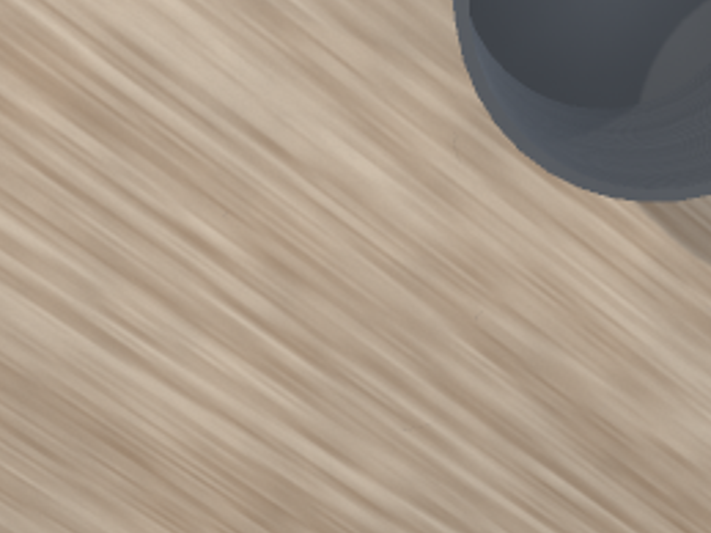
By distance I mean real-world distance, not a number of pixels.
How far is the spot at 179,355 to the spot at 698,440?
6.5 inches
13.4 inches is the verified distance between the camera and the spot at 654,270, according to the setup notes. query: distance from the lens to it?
13.4 inches
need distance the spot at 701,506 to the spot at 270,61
7.7 inches
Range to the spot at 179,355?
14.2 inches
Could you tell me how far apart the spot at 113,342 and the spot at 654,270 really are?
6.5 inches
